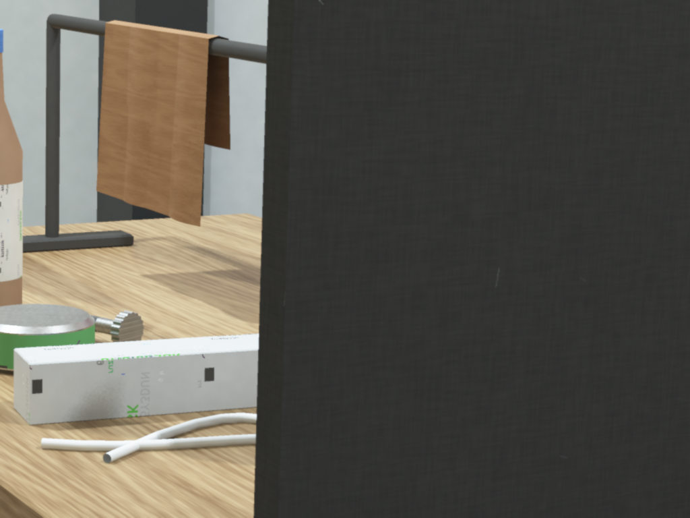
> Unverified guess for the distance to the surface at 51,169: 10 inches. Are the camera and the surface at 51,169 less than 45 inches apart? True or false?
False.
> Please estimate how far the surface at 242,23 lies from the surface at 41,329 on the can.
~133 inches.
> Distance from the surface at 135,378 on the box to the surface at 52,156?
~24 inches.
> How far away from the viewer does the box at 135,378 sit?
~45 inches.
